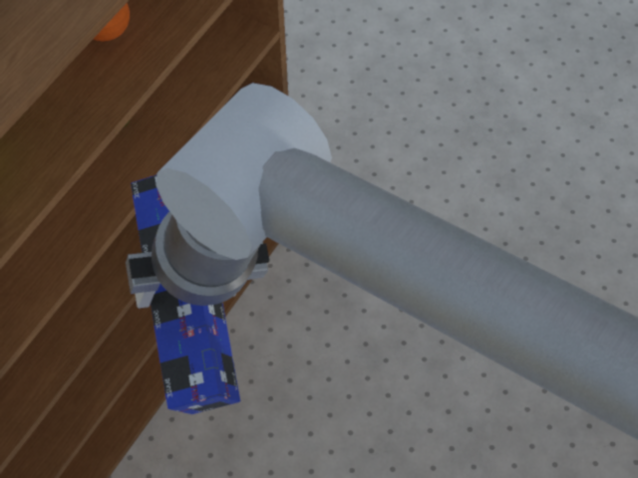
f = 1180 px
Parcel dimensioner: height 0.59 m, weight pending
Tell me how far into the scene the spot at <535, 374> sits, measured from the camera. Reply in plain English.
About 0.602 m from the camera.

